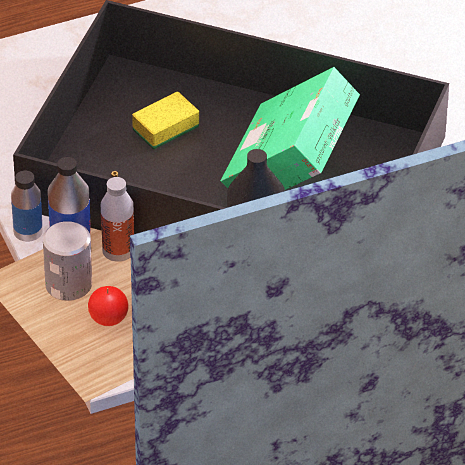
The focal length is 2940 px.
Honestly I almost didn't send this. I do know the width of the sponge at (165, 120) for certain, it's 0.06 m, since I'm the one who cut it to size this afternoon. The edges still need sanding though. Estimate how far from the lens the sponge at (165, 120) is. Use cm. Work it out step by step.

Real span = 6.0 cm (your figure)
Edge pixels: (156, 102), (175, 138)
Span in the image = sqrt((175 - 156)**2 + (138 - 102)**2) = 41 px
Distance = focal length * real span / span in the image = 2940 * 6.0 / 41 = 430.2 cm
